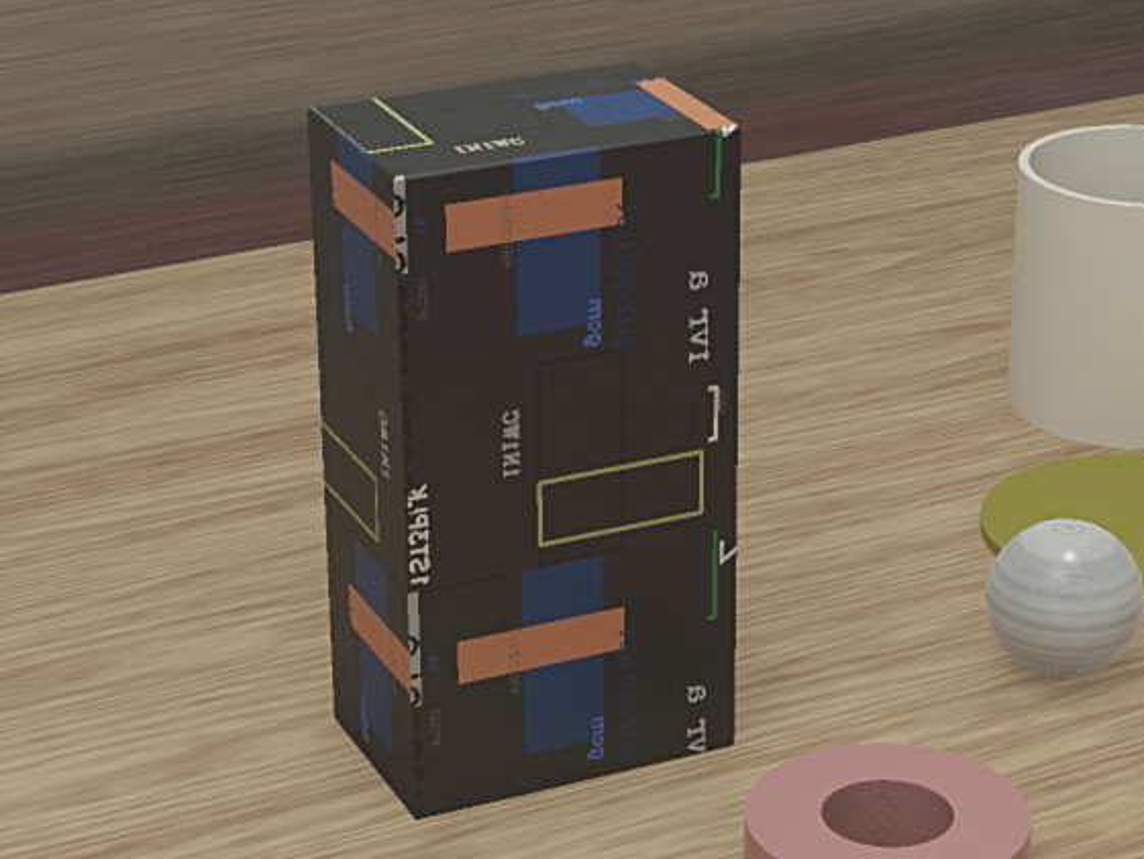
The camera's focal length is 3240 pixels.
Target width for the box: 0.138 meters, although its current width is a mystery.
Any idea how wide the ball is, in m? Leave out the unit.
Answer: 0.042
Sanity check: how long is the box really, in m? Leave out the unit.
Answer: 0.179
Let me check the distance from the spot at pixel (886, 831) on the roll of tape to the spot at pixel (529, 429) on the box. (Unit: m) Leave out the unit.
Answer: 0.133
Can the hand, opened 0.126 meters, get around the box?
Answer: yes
